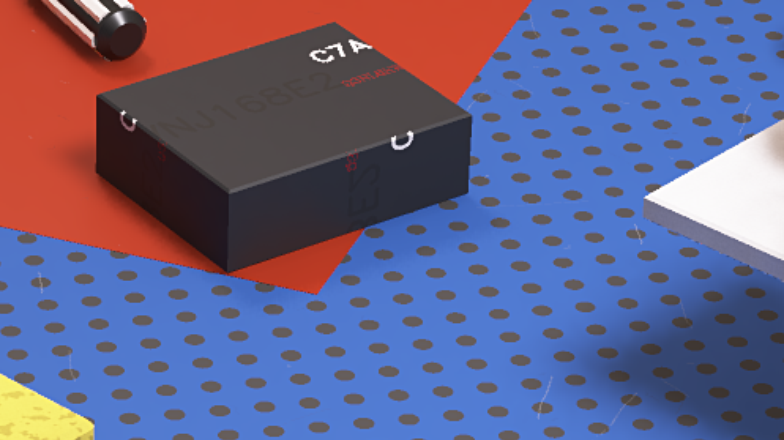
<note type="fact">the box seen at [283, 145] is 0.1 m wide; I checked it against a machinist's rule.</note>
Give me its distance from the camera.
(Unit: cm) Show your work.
True size: about 10.0 cm (given)
Endpoints: (125, 195), (445, 96)
Size in pixels = sqrt((445 - 125)^2 + (195 - 96)^2) = 335 px
Focal length: about 4700 px
Depth = focal length * true size / size in pixels = 4700 * 10.0 / 335 = 140.3 cm
